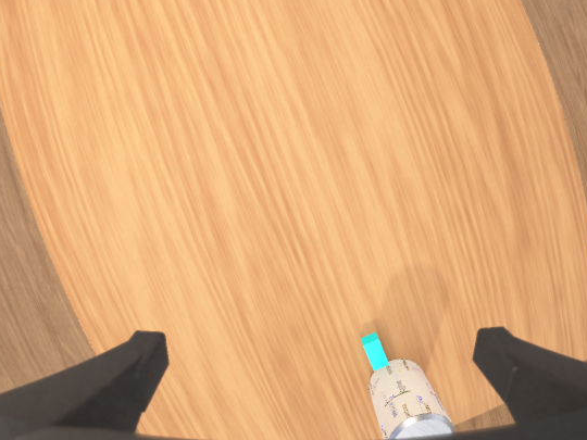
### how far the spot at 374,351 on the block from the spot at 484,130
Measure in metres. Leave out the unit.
0.266

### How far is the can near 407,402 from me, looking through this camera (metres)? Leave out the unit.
0.351

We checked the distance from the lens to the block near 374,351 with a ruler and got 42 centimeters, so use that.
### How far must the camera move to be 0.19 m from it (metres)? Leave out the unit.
0.23

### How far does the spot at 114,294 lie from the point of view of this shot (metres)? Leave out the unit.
0.437

